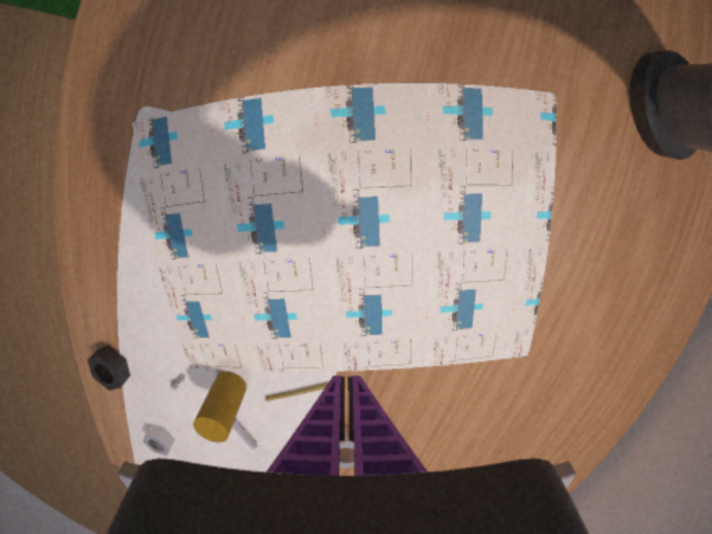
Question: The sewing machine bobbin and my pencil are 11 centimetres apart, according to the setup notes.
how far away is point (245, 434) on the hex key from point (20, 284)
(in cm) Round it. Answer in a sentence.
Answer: As the crow flies, point (245, 434) on the hex key to point (20, 284) is 183 centimetres.

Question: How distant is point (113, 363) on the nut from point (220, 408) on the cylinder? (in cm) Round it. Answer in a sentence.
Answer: As the crow flies, point (220, 408) on the cylinder to point (113, 363) on the nut is 13 centimetres.

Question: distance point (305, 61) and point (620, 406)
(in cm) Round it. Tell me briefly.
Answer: Straight-line distance, point (305, 61) to point (620, 406): 47 centimetres.

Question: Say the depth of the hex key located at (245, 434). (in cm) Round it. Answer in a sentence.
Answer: The distance between the lens and the hex key located at (245, 434) is 30 centimetres.

